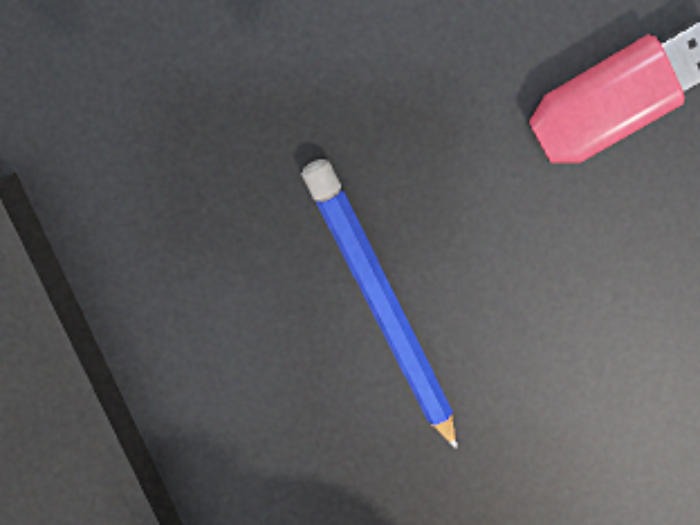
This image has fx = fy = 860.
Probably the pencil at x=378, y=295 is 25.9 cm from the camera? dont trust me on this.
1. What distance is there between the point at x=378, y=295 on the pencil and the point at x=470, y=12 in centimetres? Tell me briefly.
Roughly 6.9 cm in a straight line.
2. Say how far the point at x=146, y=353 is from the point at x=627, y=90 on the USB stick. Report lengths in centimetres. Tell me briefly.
Looks like 13.4 cm.
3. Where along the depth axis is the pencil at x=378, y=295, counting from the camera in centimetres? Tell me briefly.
Roughly 21.1 cm.
